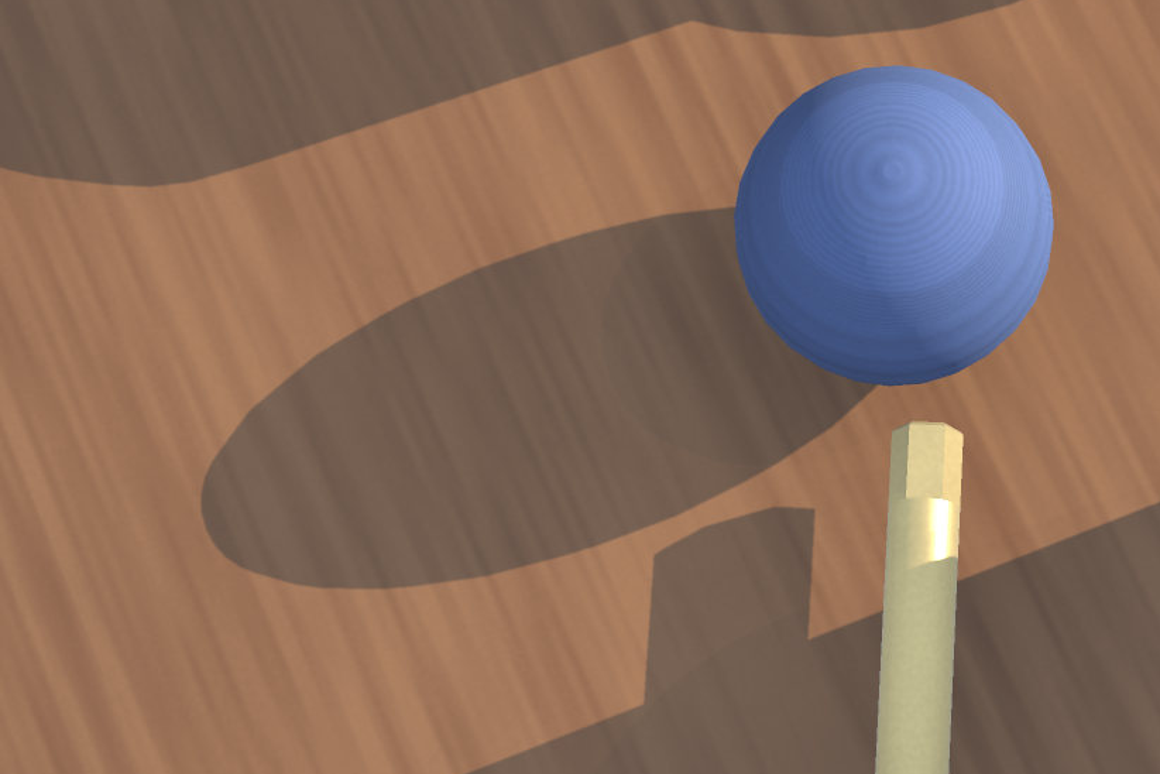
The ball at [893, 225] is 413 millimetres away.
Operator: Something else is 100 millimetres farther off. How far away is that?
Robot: 513 millimetres.
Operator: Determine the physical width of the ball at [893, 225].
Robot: Roughly 39 millimetres.
